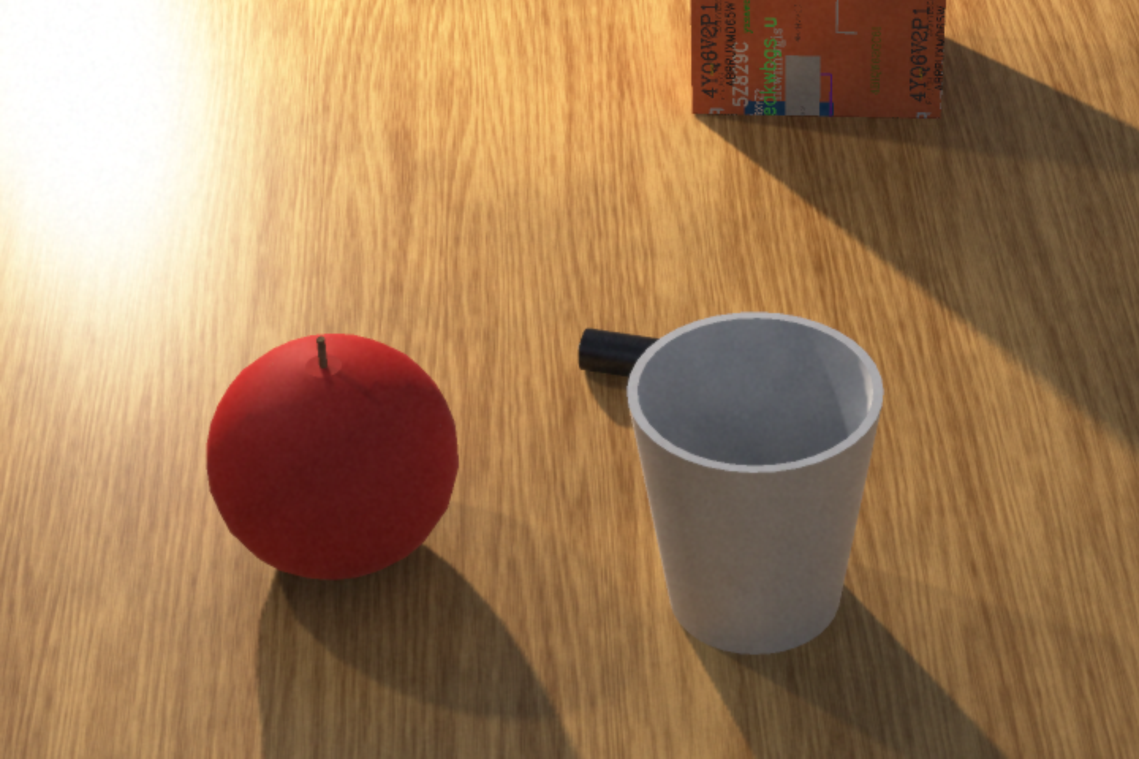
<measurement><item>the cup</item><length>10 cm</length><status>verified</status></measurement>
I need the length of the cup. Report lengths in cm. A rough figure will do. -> 10 cm
